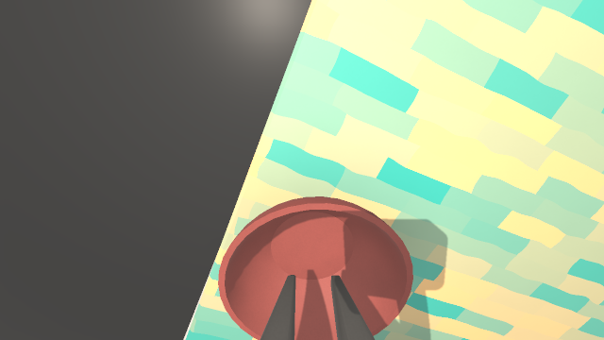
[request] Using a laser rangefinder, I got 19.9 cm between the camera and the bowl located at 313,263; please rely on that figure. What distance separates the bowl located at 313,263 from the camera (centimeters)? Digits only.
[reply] 19.9
